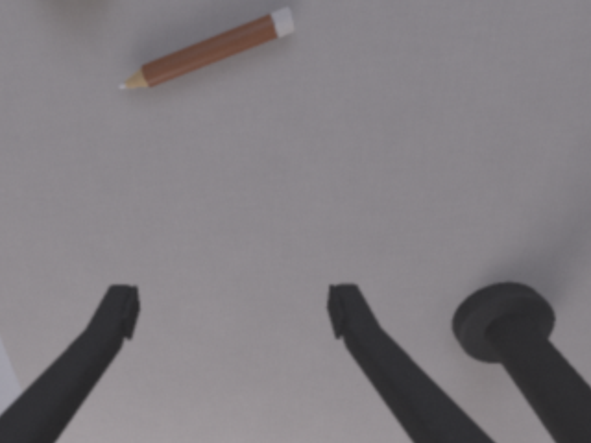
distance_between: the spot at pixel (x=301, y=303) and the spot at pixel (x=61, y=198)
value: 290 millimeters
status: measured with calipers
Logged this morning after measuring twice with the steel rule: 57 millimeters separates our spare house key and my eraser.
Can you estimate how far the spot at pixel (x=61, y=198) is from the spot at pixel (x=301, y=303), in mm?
290
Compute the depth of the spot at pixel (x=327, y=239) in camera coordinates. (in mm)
458
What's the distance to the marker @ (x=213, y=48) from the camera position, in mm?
333
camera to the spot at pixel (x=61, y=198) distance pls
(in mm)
399
